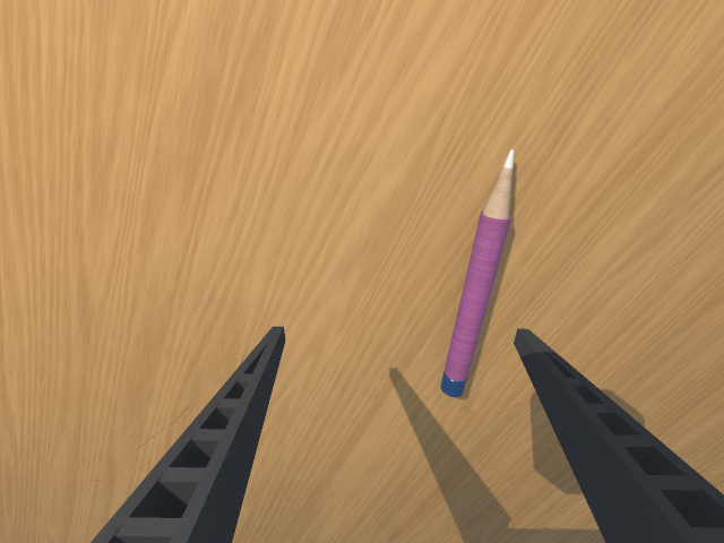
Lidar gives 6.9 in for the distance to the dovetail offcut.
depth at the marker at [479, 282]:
5.9 in
